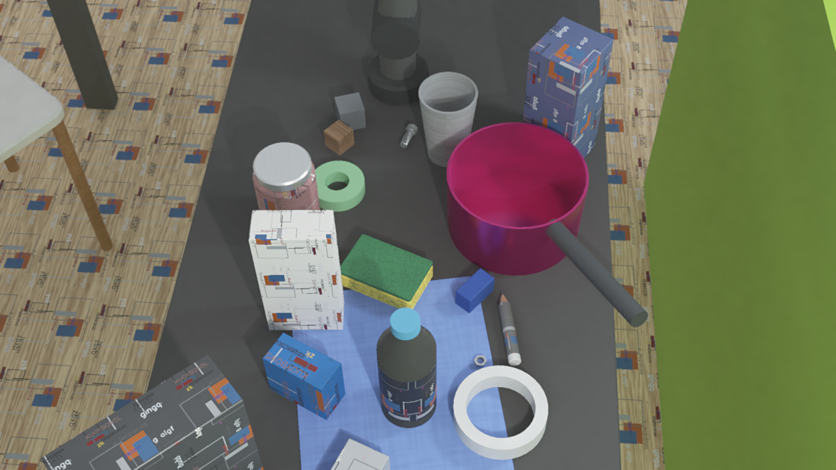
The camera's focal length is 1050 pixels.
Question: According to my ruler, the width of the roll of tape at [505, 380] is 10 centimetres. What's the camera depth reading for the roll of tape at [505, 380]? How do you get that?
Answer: True size = 10.0 cm (as stated)
Endpoints: (453, 412), (547, 412)
Apparent size = 547 − 453 = 94 px
Depth = focal length × true size ÷ apparent size = 1050 × 10.0 ÷ 94 = 111.7 cm
